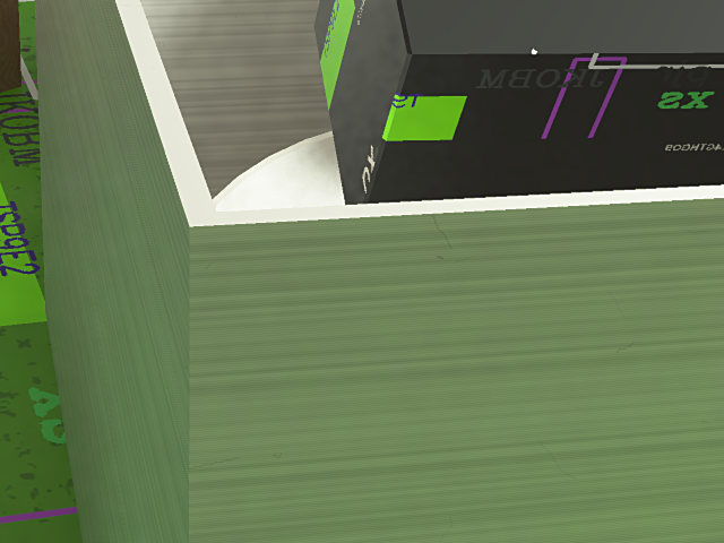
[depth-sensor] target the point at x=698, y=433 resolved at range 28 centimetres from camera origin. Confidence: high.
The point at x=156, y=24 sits 57 centimetres from the camera.
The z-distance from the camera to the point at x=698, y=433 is 28 centimetres.
